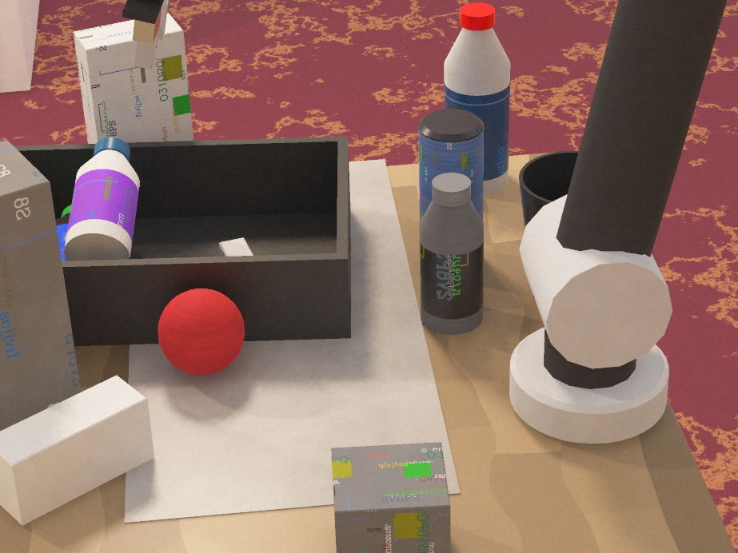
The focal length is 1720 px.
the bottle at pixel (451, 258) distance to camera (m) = 1.33
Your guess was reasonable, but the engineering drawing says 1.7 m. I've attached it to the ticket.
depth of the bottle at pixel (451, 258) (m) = 1.7
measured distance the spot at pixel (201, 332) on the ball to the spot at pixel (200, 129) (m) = 2.4
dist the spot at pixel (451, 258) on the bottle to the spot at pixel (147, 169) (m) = 0.41
